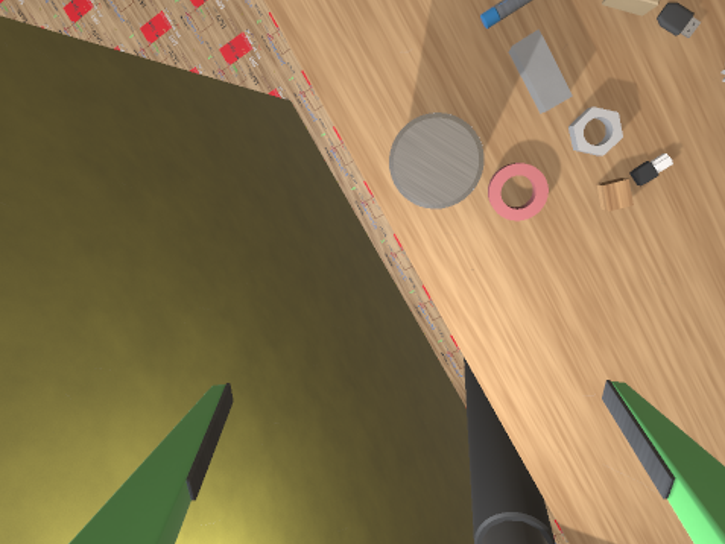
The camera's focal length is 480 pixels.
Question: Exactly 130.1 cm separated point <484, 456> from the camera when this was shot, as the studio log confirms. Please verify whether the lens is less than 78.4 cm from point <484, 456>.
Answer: No

